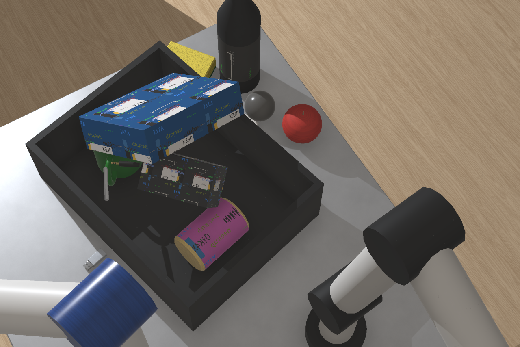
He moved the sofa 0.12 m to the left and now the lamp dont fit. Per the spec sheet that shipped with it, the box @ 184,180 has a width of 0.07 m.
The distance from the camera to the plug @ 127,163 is 1.47 m.
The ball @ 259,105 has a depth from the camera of 1.57 m.
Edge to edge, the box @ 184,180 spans 0.07 m.
